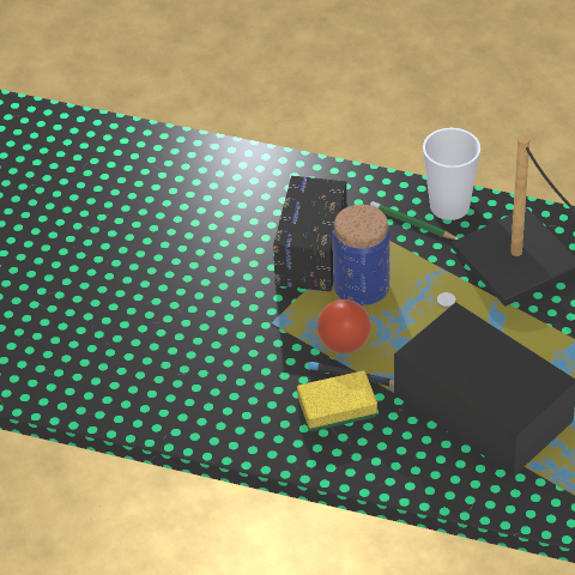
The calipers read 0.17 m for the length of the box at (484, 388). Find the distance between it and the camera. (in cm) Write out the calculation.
Physical size = 17.0 cm, as given
Edge pixels: (412, 337), (556, 435)
Size in pixels = √((556 − 412)² + (435 − 337)²) = 174 px
Focal length ≈ 2150 px
Depth = focal length × physical size ÷ size in pixels = 2150 × 17.0 ÷ 174 = 210.1 cm
